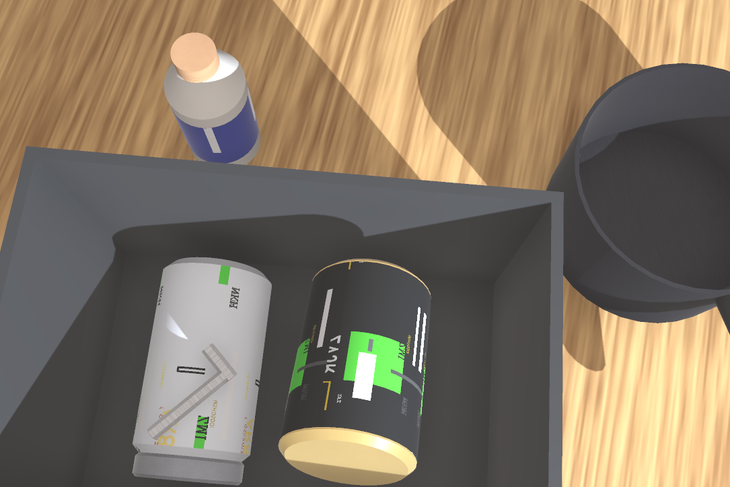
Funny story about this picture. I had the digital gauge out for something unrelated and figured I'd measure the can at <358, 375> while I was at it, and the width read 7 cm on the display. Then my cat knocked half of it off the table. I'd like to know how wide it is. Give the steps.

Actual span ≈ 7.0 cm (your figure)
No estimate is needed, so the answer is 7.0 cm.
